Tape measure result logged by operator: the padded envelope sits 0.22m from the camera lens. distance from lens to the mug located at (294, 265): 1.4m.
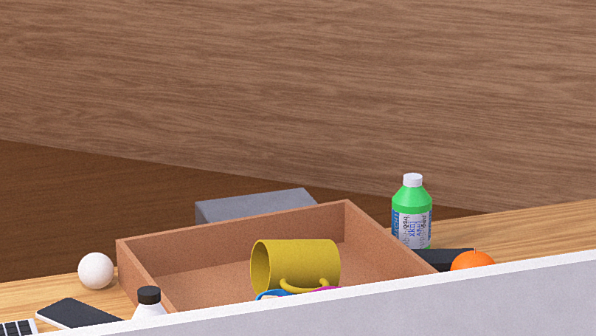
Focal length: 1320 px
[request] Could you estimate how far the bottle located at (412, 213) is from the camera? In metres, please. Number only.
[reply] 1.58
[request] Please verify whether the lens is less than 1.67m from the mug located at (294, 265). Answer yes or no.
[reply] Yes.
